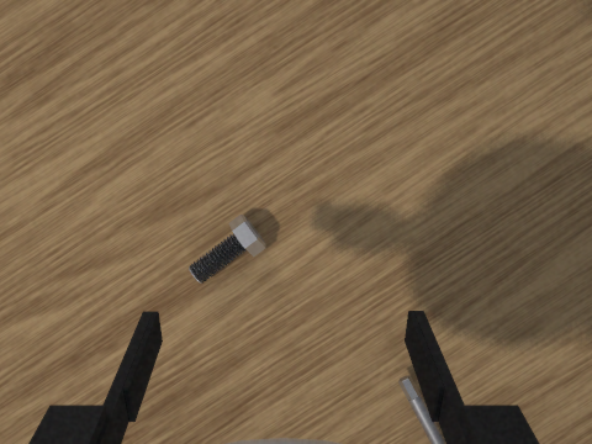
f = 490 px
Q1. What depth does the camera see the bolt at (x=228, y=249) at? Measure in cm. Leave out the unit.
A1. 24.5

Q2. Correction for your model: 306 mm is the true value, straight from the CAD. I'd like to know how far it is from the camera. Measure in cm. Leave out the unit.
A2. 30.6

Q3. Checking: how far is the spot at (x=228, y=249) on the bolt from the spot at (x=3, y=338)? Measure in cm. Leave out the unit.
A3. 16.7

